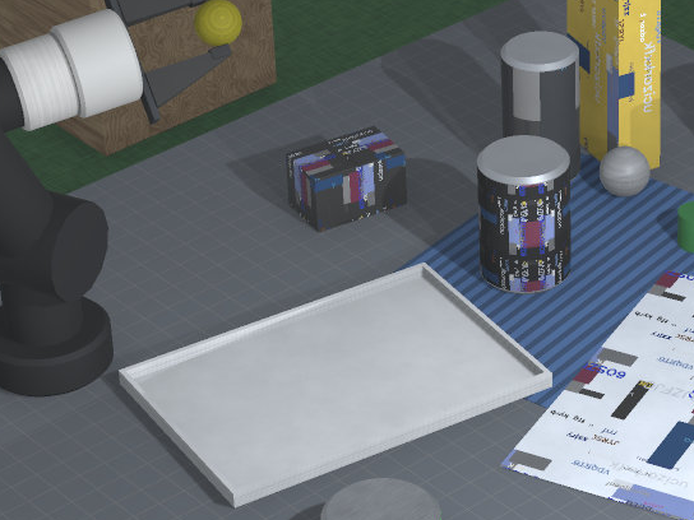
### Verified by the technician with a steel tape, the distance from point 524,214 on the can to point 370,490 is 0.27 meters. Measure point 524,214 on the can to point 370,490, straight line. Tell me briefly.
Using the given value, 0.27 meters.

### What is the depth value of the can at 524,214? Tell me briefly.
1.98 meters.

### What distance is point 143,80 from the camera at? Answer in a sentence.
It's 2.05 meters away.

